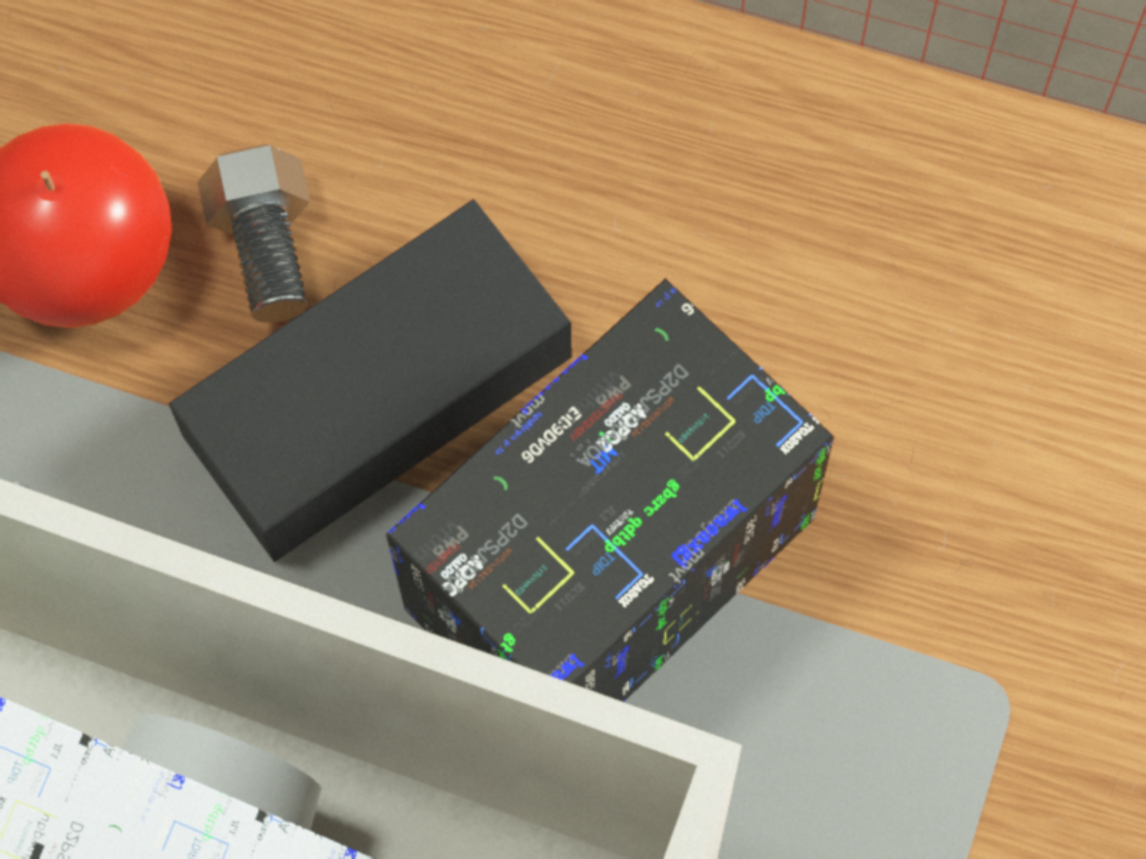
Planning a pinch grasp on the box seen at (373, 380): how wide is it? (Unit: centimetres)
6.2cm

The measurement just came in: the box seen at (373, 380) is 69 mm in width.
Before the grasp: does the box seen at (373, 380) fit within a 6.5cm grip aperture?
no

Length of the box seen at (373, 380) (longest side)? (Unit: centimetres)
13.6cm

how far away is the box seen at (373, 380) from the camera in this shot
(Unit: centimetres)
100.4cm

